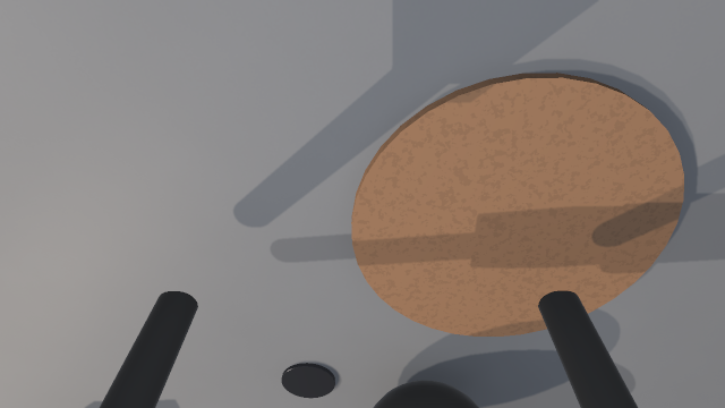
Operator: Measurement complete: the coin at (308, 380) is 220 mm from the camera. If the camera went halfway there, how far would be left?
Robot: 110 mm
